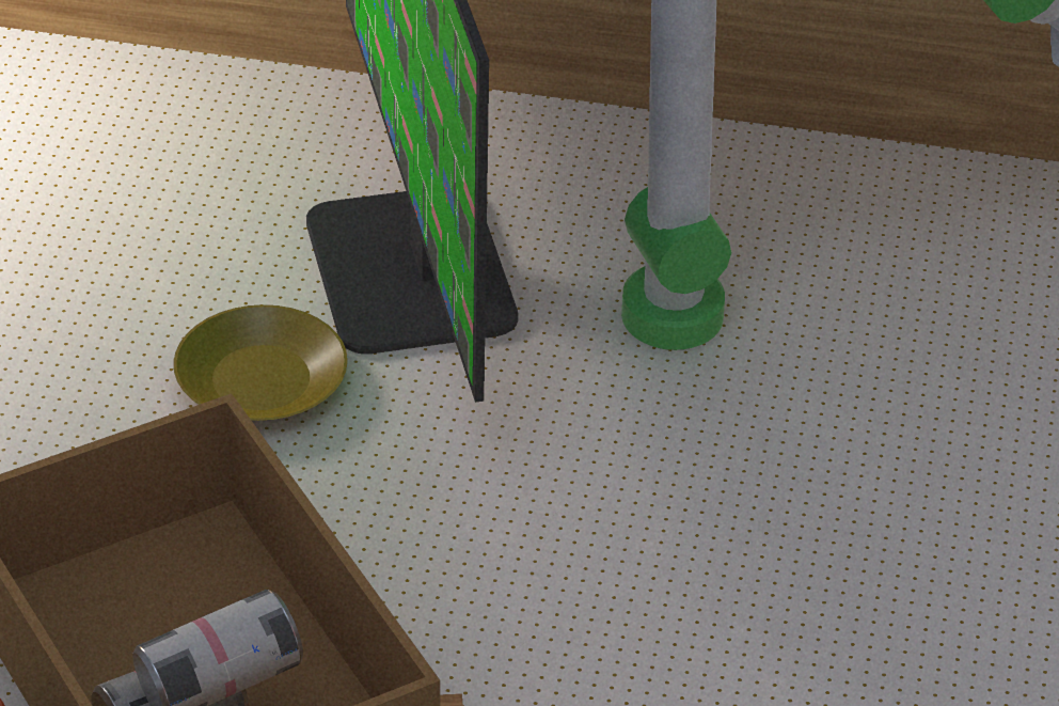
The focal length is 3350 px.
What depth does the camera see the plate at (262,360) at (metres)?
~3.08 m
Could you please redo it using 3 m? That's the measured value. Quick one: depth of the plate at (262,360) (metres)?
3 m
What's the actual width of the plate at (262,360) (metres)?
~0.15 m
